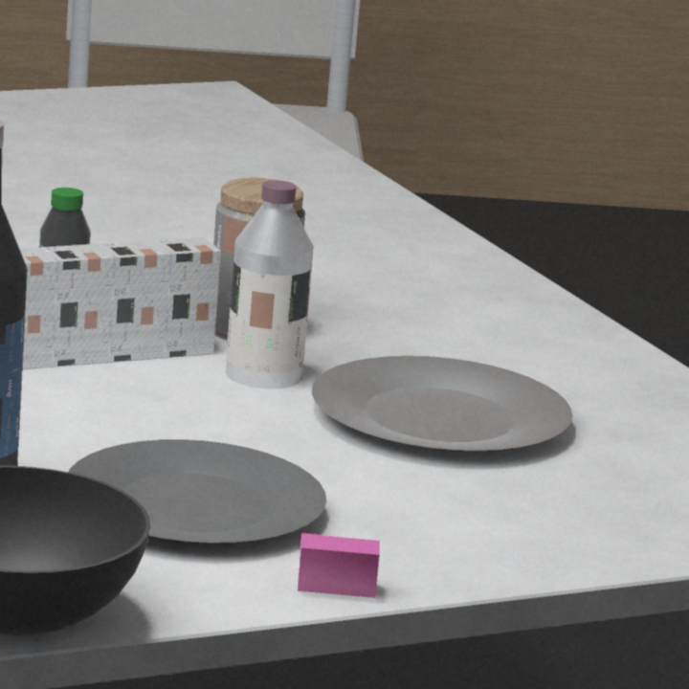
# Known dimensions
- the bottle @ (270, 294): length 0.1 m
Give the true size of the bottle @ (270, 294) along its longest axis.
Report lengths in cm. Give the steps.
Real size ≈ 10.0 cm (given)
Answer: 10.0 cm
